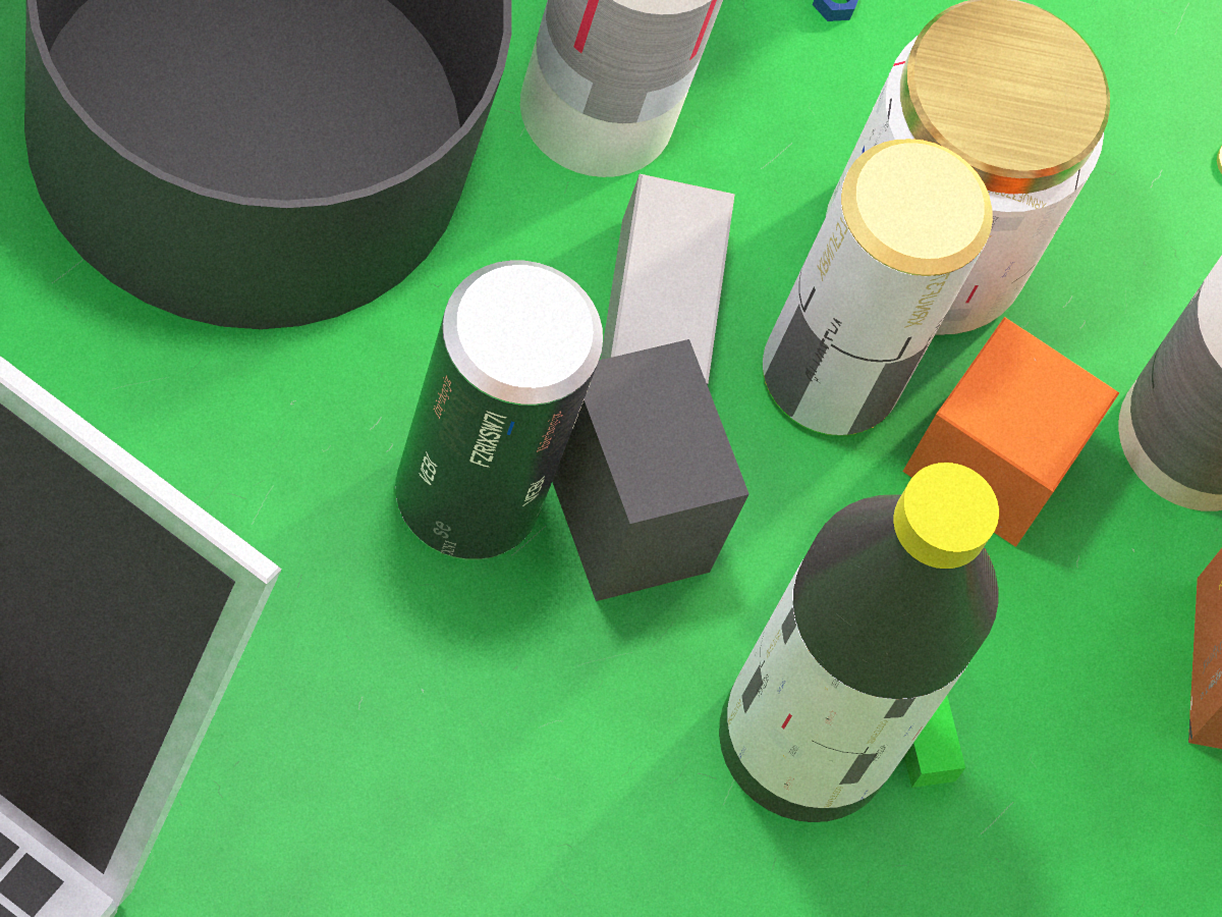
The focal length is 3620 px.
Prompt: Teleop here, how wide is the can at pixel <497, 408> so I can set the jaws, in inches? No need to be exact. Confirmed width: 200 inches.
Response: 200 inches can't be right. It looks like about 2 inches.

